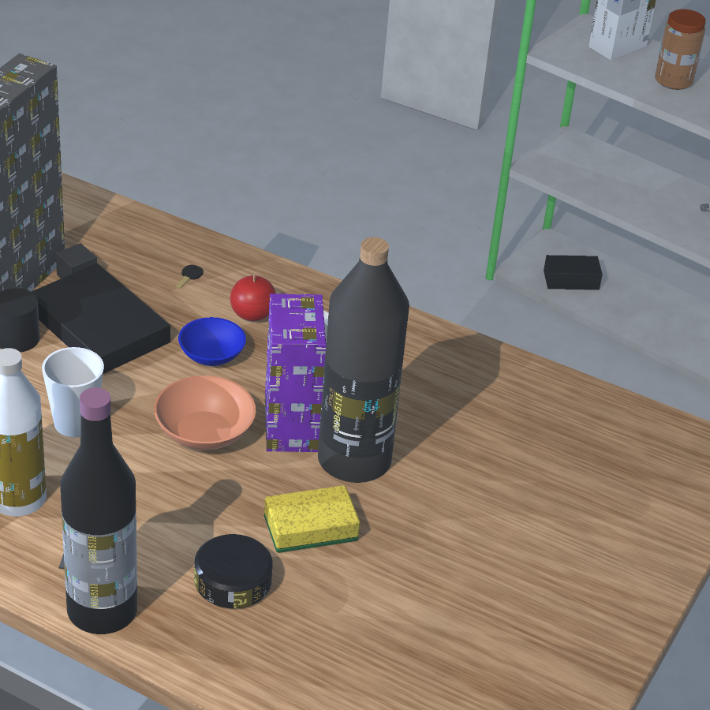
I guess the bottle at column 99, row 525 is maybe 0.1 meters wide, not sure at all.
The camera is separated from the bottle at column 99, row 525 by 1.76 meters.
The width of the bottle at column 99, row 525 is 0.07 meters.
